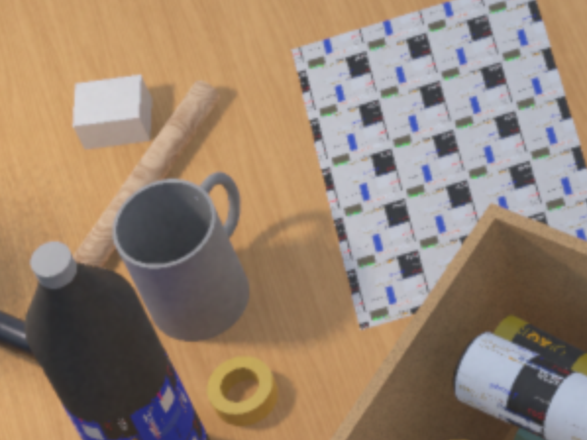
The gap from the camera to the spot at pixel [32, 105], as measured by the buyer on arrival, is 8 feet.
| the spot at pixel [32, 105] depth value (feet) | 8 |
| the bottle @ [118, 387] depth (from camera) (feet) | 7 |
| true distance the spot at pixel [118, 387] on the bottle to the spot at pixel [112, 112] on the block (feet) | 1 |
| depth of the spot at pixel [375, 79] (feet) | 8 |
